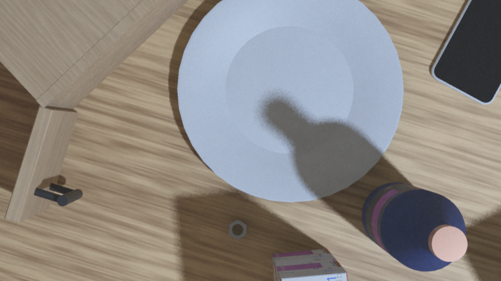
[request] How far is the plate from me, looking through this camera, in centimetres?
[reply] Its depth is about 126.1 cm.
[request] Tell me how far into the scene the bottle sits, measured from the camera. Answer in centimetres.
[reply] Maybe 102.6 cm.
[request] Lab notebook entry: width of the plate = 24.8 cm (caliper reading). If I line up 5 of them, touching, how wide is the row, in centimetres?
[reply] It works out to 124 cm.
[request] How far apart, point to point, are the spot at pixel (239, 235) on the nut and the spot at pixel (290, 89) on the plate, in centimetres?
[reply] Straight line: 17.2 cm.
